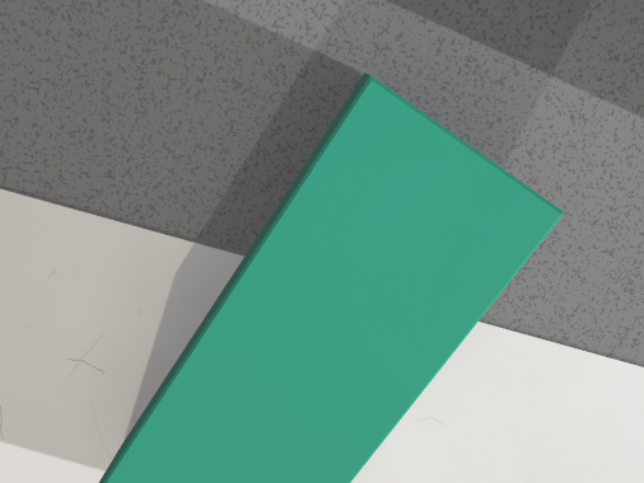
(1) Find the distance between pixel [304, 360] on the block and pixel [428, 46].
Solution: About 107 mm
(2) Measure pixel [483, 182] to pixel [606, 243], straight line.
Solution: About 93 mm
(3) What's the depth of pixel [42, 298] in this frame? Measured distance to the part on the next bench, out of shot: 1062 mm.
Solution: About 229 mm
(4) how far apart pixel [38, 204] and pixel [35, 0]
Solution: About 63 mm
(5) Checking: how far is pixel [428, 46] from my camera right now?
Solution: About 203 mm
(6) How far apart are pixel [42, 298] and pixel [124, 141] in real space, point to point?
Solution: About 64 mm
